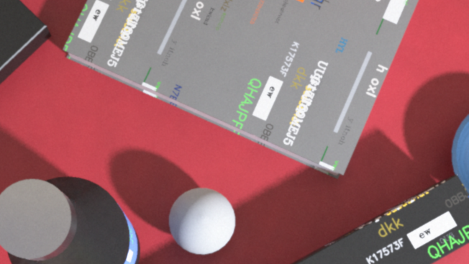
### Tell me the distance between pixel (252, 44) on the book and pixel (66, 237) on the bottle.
about 10.7 in

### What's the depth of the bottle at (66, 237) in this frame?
about 11.4 in

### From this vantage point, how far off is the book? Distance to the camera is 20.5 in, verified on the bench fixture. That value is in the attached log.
20.5 in

